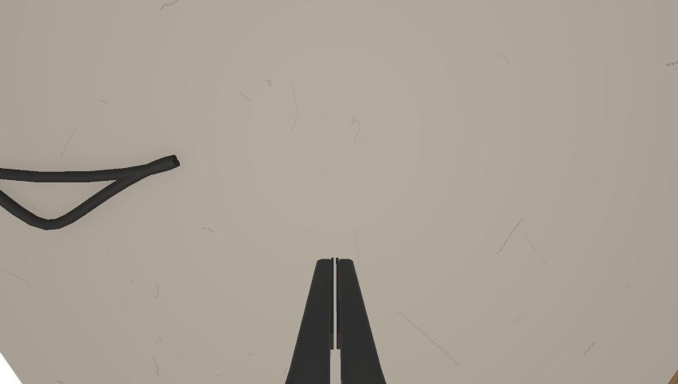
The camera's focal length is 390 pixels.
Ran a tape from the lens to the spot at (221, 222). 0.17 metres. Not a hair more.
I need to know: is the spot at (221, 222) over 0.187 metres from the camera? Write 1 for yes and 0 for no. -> 0
